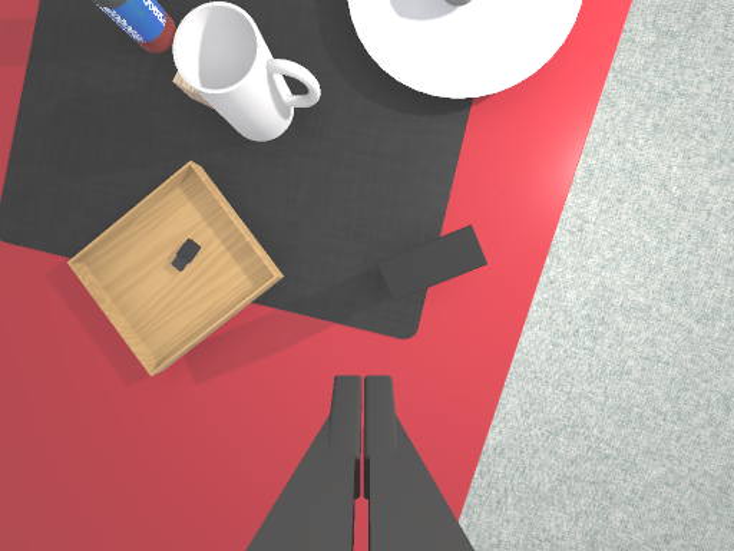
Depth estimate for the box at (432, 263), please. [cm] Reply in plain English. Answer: The camera sees the box at (432, 263) at a depth of 19.7 centimeters.
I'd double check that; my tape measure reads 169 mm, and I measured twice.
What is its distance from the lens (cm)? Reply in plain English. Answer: Relative to the camera, the box at (432, 263) sits at a depth of 16.9 centimeters.
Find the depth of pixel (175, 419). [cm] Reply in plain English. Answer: The range from the camera to pixel (175, 419) is 26.7 centimeters.
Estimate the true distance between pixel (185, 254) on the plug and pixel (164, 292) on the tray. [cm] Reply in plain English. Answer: Straight-line distance, pixel (185, 254) on the plug to pixel (164, 292) on the tray: 4.2 centimeters.
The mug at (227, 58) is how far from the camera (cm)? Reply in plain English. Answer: The range from the camera to the mug at (227, 58) is 22.7 centimeters.
